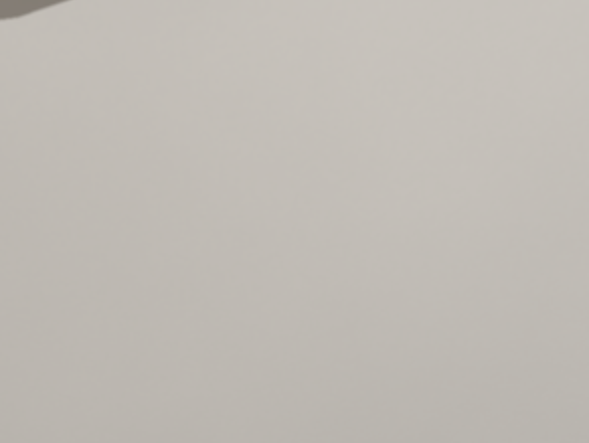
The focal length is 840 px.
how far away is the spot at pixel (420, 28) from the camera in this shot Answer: Measured from the camera, the spot at pixel (420, 28) is 92mm away.
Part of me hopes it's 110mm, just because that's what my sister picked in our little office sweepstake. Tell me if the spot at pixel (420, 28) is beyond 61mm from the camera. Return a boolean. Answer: true
